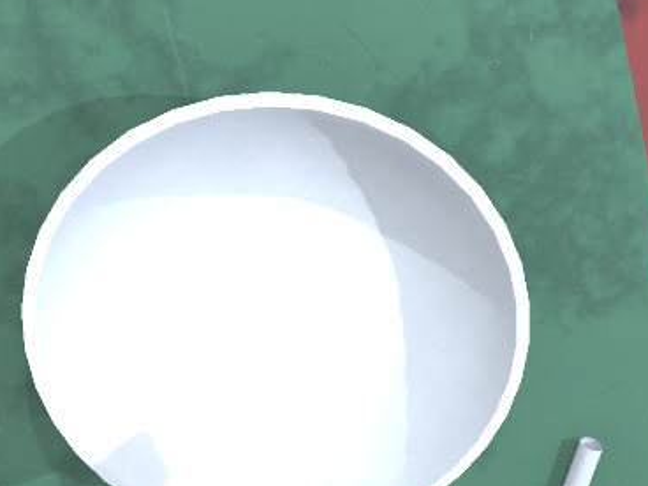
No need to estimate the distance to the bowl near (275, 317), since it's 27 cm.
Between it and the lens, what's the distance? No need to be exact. 27 cm
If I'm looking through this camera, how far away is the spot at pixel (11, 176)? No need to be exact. 26 cm
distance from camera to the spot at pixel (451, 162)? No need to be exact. 22 cm
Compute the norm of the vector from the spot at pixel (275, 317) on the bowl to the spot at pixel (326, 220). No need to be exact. 4 cm
